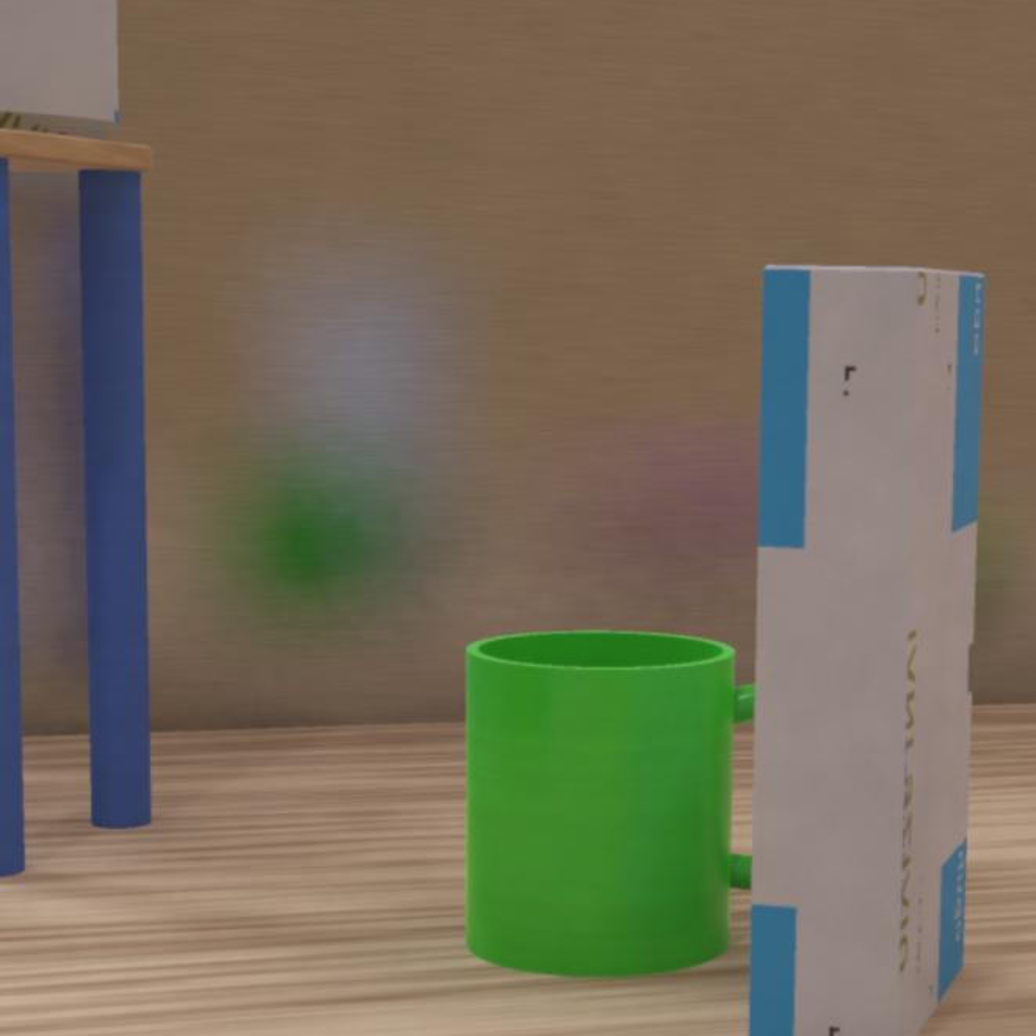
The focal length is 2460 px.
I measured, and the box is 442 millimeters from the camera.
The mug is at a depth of 502 millimeters.
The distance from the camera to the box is 442 millimeters.
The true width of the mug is 56 millimeters.
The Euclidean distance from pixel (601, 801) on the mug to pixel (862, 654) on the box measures 85 millimeters.
